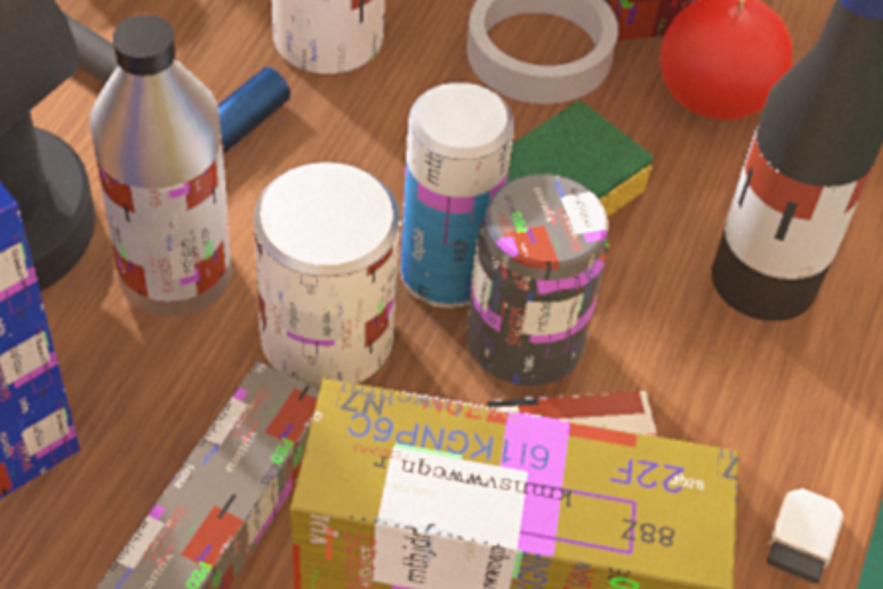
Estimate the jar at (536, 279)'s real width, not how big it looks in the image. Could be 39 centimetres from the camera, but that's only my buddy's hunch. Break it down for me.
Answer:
Distance ≈ 74.7 cm
Edges: (474, 269), (597, 290)
Apparent size = √((597 − 474)² + (290 − 269)²) = 125 px
Focal length ≈ 1470 px
Physical size = distance × apparent size ÷ focal length = 74.7 × 125 ÷ 1470 = 6.4 cm
